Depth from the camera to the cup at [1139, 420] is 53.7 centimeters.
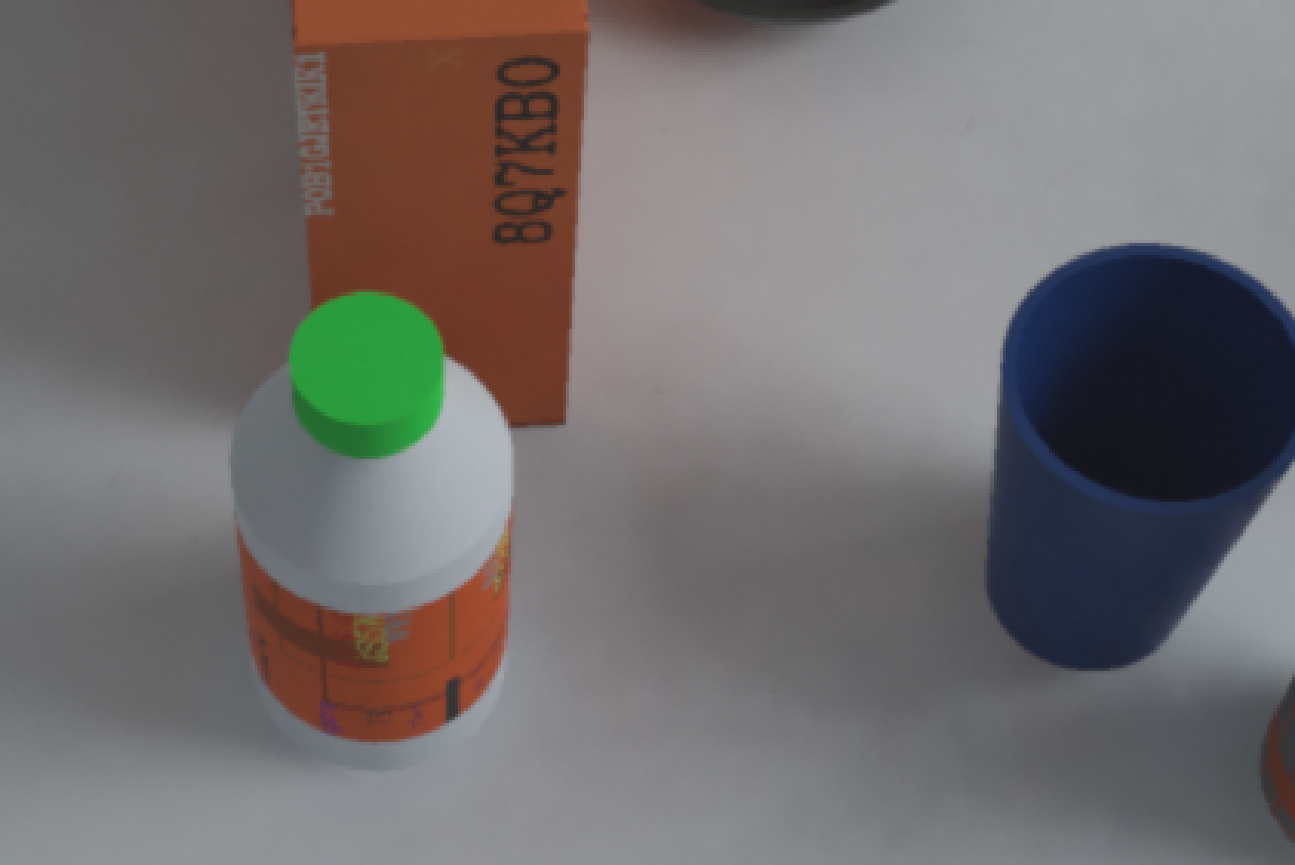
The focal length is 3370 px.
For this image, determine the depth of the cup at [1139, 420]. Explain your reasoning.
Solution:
Distance from the camera ≈ 53.7 cm, as given
So the depth is 53.7 cm.
